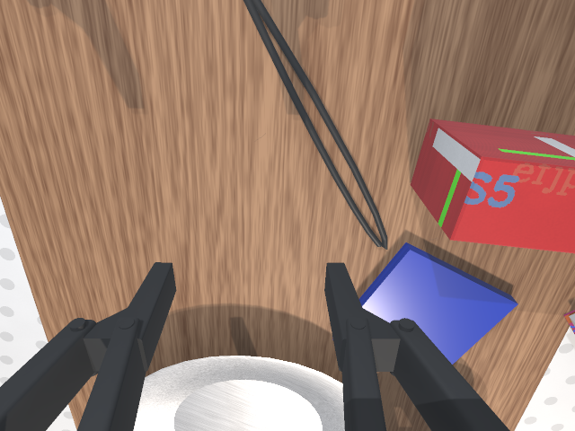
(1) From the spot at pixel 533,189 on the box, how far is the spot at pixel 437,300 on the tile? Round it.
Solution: Just about 10 cm.
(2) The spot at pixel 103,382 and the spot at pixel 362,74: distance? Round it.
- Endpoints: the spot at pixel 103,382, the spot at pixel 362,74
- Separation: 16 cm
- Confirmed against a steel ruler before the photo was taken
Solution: I get 16 cm.
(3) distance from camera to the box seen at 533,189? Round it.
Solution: The depth is 15 cm.
